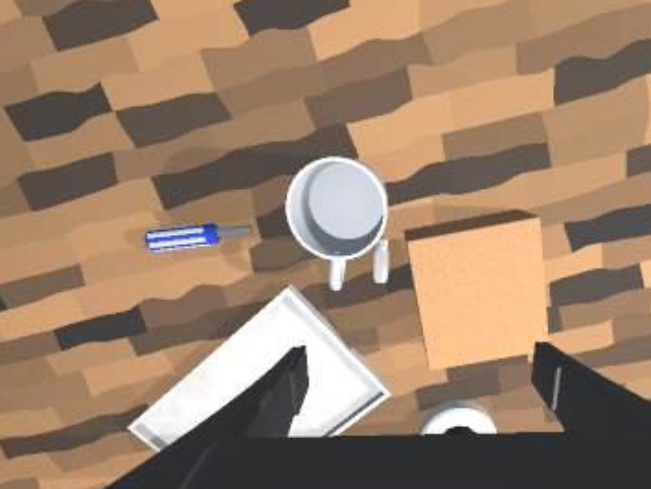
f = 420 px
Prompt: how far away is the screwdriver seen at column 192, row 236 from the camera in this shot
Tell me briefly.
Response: Depth: 434 millimetres.

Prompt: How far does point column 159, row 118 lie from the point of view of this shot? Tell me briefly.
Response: 440 millimetres.

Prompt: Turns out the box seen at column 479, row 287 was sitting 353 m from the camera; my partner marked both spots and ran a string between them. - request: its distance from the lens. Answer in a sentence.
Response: I think there's been a mix-up: it looks like 353 millimetres, not 353 m.

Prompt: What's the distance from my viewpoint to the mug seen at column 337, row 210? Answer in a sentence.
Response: It's about 425 millimetres away.

